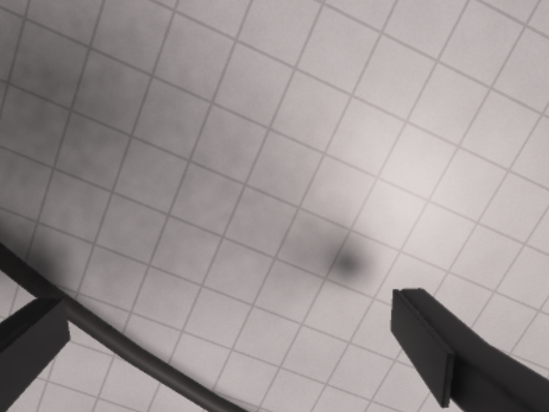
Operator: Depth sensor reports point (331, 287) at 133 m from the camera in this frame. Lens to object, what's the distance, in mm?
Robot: I think there's been a mix-up: it looks like 133 millimeters, not 133 m.
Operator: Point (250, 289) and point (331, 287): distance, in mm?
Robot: Approximately 30 millimeters.
